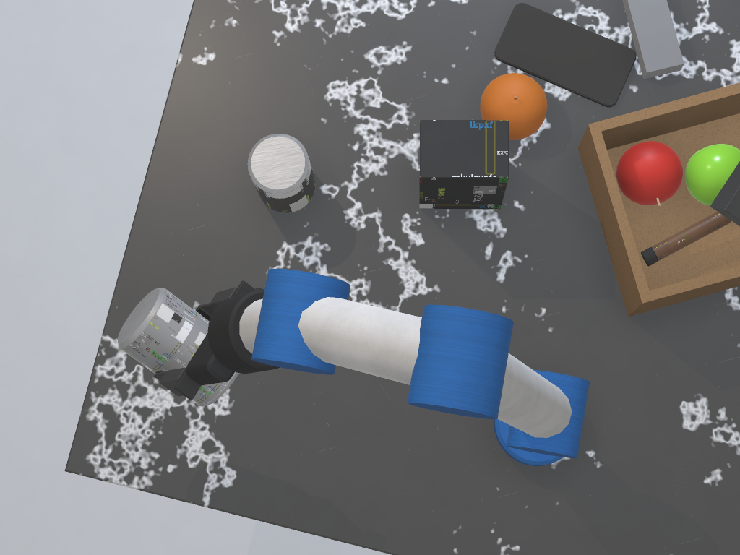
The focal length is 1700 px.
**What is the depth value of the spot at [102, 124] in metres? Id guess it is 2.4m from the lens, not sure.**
2.71

